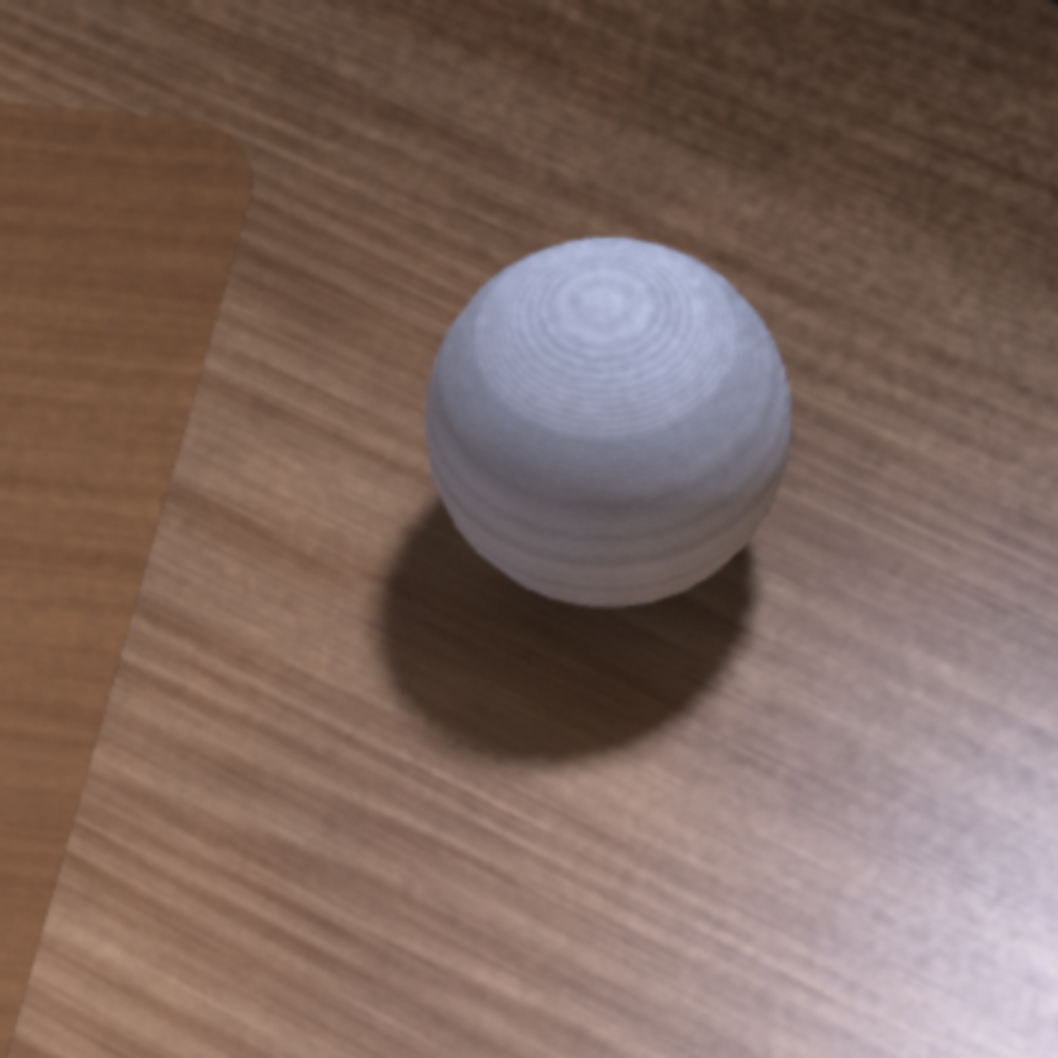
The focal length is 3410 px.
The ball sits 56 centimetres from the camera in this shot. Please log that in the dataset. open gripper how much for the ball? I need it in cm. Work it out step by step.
Depth ≈ 56.0 cm (given)
Edges: (479, 293), (737, 551)
Span in pixels = √((737 − 479)² + (551 − 293)²) = 365 px
Physical span = depth × span in pixels / focal length = 56.0 × 365 / 3410 = 6.0 cm
